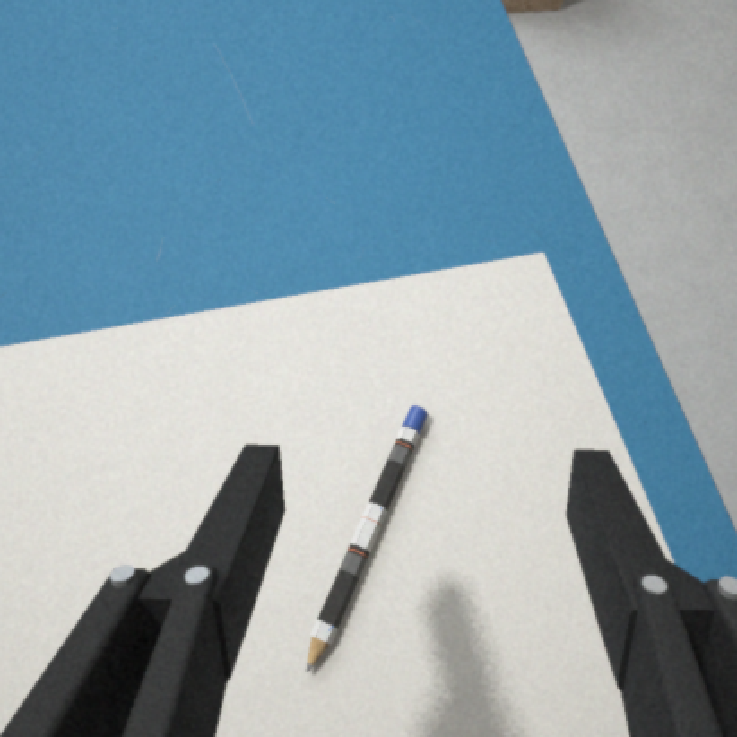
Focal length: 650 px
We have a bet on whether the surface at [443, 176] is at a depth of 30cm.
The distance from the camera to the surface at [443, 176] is 39.1cm.
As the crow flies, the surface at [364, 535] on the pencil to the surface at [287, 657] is 5.8cm.
